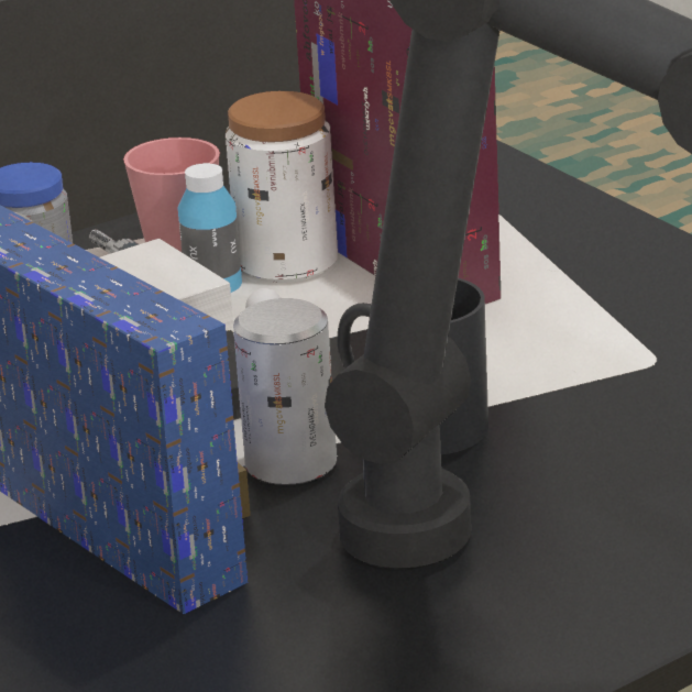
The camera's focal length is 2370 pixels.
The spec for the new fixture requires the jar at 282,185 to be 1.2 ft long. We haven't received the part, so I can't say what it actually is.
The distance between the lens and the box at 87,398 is 5.1 ft.
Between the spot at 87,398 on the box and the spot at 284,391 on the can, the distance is 0.5 ft.
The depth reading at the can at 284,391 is 5.4 ft.
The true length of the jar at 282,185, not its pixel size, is 0.5 ft.
